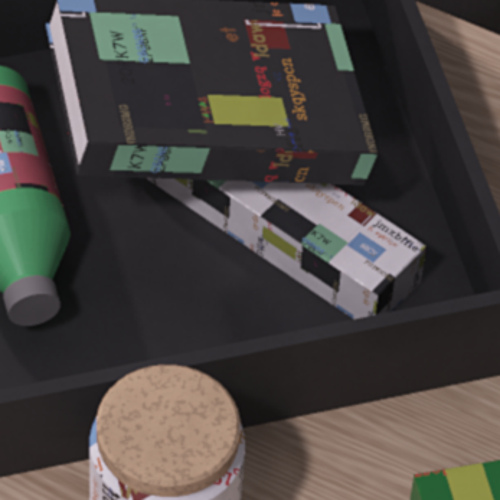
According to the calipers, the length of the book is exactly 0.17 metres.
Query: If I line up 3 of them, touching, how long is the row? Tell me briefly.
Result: Going by the figure you gave, it's 0.51 metres.
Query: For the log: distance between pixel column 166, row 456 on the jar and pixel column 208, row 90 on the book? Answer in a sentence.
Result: Taking depth into account, pixel column 166, row 456 on the jar and pixel column 208, row 90 on the book are 0.25 metres apart.
